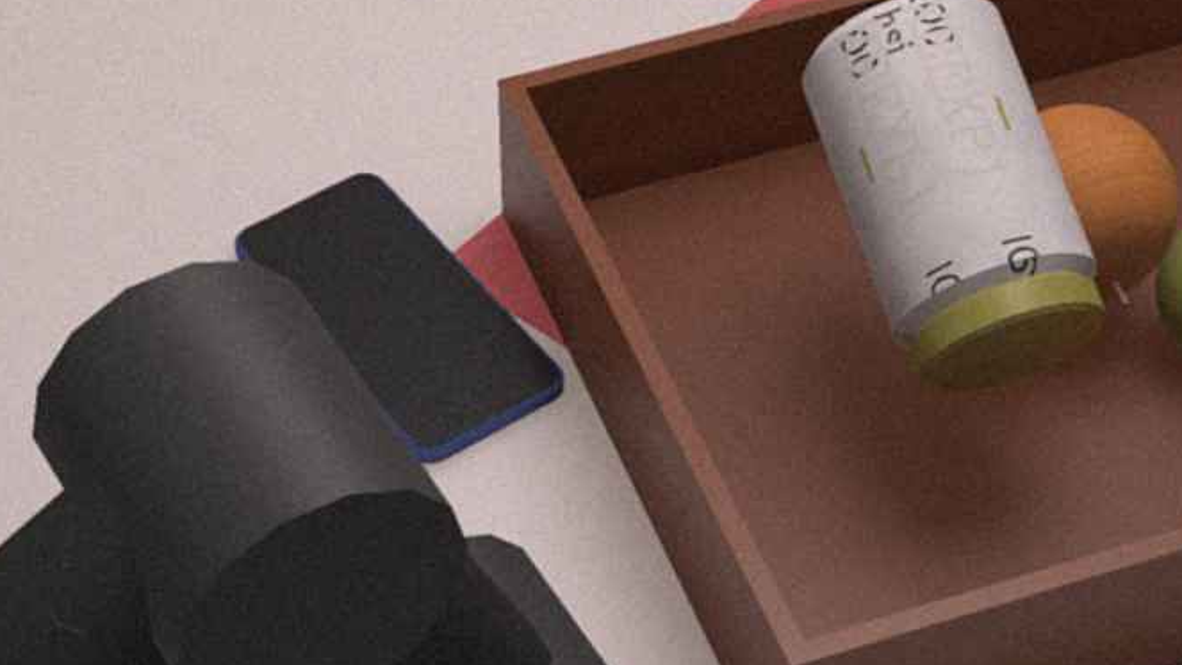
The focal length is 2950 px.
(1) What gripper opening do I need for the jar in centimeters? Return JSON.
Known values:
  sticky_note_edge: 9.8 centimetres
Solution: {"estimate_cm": 7.5}
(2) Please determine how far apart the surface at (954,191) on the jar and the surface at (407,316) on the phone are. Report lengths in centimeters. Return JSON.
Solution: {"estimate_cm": 24}
